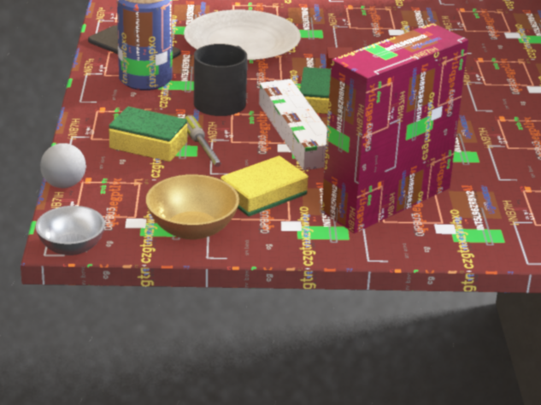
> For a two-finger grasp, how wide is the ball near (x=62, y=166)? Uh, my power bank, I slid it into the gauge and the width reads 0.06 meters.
0.05 meters
